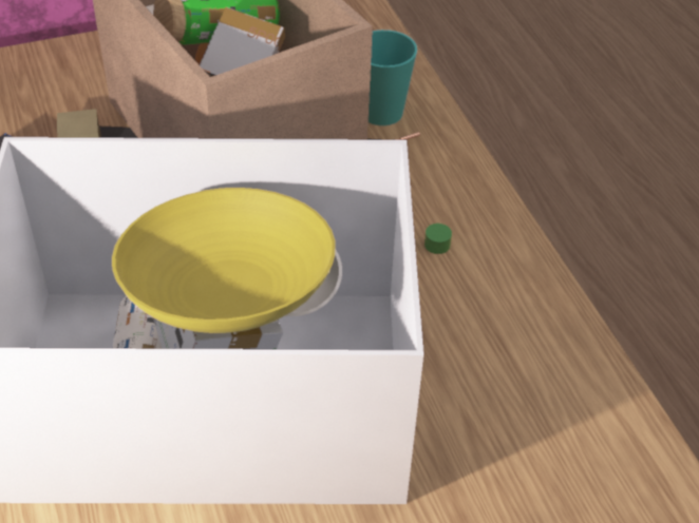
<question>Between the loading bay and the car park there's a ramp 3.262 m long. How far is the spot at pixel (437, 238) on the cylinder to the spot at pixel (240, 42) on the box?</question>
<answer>roughly 0.31 m</answer>
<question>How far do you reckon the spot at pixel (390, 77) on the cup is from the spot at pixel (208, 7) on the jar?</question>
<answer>roughly 0.24 m</answer>
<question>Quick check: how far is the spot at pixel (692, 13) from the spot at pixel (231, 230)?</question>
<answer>roughly 2.338 m</answer>
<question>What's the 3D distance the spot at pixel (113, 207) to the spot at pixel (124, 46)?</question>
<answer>roughly 0.269 m</answer>
